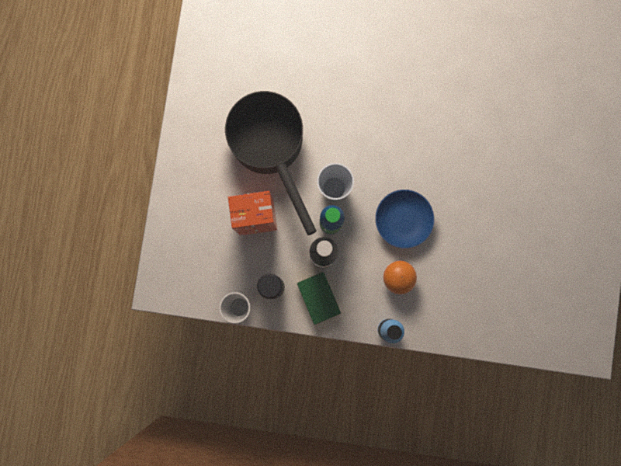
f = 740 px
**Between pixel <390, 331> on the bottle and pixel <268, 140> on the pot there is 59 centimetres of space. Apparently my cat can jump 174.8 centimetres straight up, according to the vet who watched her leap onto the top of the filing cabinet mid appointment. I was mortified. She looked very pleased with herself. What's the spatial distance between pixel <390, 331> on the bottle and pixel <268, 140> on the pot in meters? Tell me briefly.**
That's given as 0.59 m.

